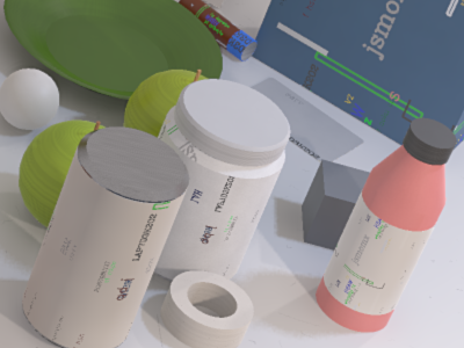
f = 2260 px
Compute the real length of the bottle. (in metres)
0.15m.
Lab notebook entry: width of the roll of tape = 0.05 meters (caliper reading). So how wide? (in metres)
0.05m.
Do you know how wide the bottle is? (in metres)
0.05m.
